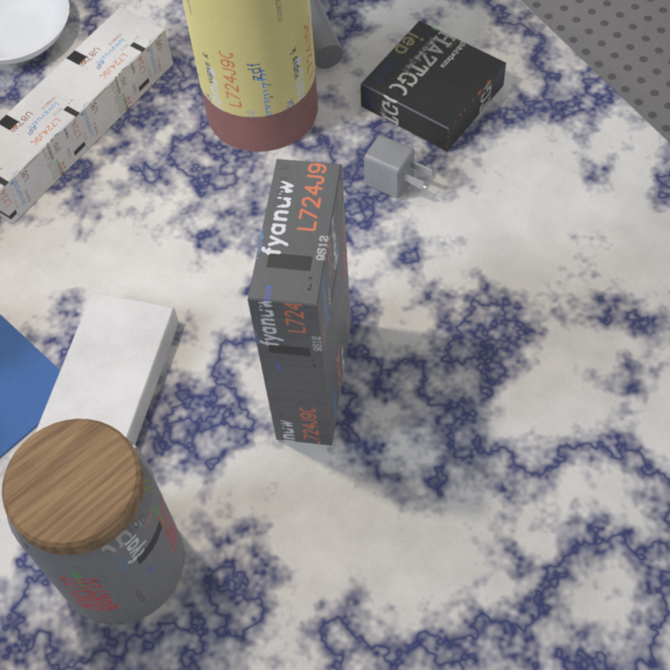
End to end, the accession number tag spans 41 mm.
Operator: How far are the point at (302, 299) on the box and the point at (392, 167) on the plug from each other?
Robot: 250 mm
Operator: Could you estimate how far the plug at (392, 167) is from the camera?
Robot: 810 mm
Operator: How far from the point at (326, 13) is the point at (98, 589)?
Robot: 529 mm
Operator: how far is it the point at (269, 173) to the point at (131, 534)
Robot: 353 mm
